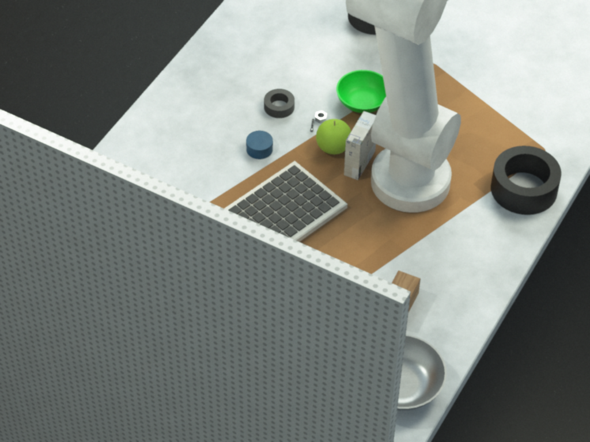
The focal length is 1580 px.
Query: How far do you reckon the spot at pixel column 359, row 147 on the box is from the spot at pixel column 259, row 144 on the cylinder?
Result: 19 centimetres
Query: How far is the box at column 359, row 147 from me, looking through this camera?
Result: 262 centimetres
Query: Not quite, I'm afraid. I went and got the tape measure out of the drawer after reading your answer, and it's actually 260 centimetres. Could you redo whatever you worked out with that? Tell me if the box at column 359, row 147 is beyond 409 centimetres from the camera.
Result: no
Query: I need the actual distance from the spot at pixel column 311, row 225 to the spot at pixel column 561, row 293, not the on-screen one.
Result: 89 centimetres
